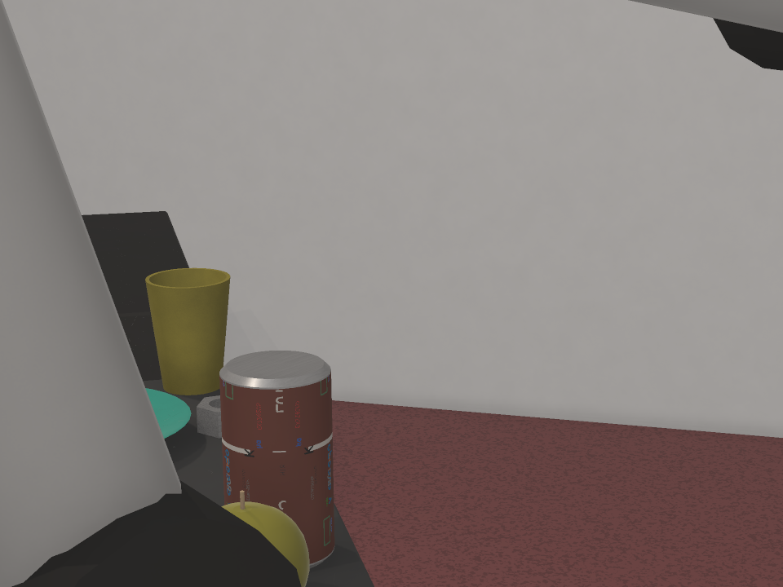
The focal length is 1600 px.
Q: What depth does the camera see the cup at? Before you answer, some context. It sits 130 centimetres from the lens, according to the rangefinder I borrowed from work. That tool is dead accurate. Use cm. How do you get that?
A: Depth = 130.0 cm, as given
There's nothing to calculate: the depth is 130.0 cm.
